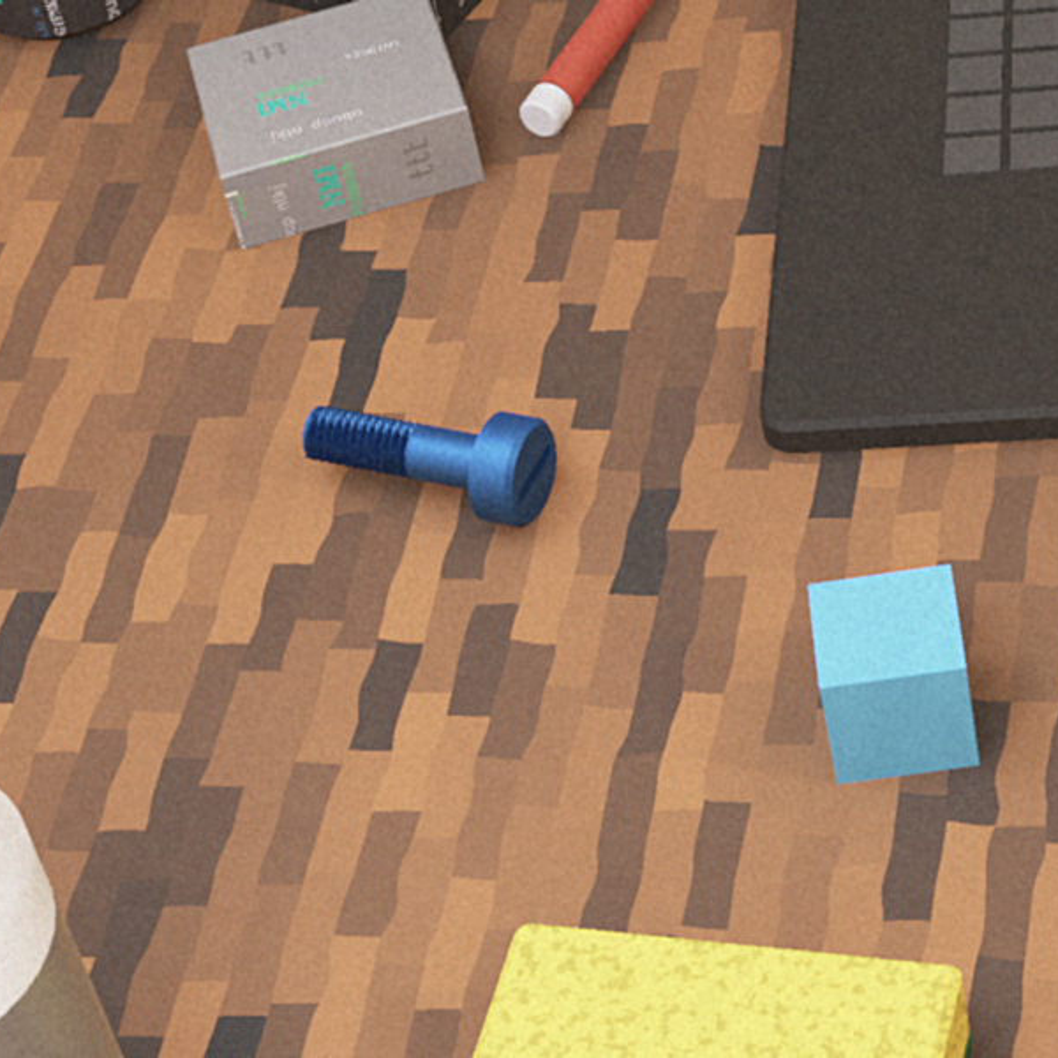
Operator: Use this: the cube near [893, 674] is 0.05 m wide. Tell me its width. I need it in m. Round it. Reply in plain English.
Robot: For the cube near [893, 674], the width is 0.05 m.
